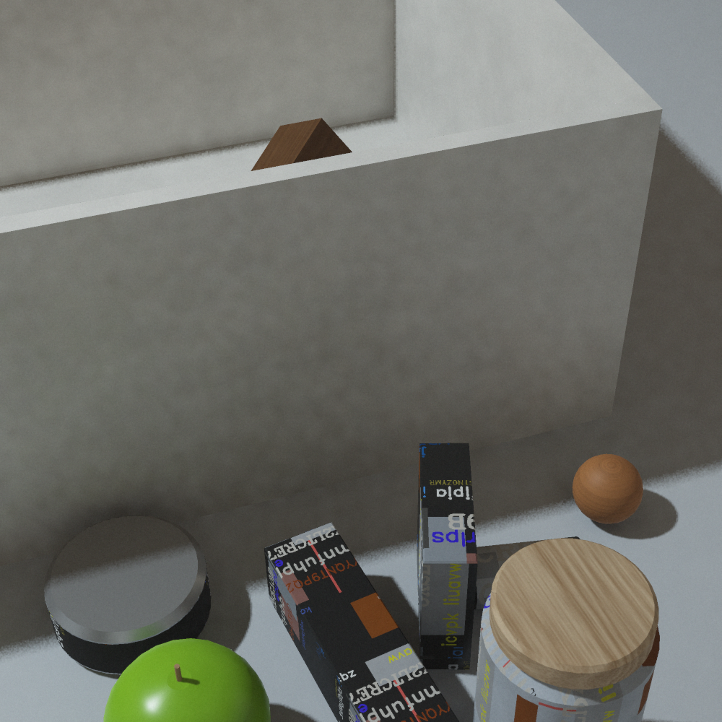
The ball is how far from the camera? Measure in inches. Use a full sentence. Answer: In camera coordinates, the ball has a depth of 27.2 inches.
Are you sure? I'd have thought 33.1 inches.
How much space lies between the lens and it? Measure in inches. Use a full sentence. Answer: The ball is at a depth of 27.2 inches.
